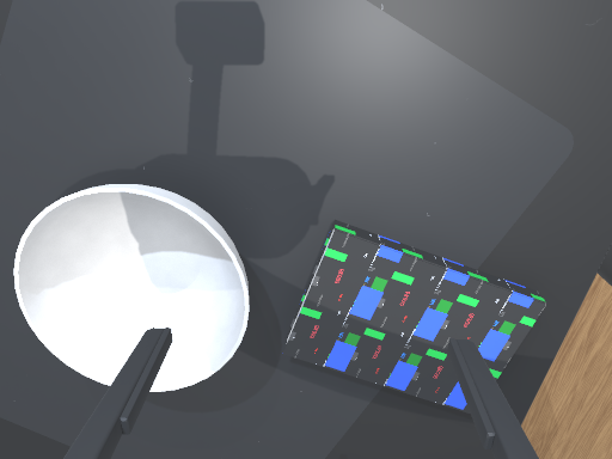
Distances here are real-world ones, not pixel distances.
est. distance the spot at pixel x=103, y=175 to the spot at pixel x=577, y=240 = 376 millimeters
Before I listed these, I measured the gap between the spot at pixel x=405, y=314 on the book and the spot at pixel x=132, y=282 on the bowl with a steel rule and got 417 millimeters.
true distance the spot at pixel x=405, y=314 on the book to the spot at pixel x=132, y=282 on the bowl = 417 millimeters
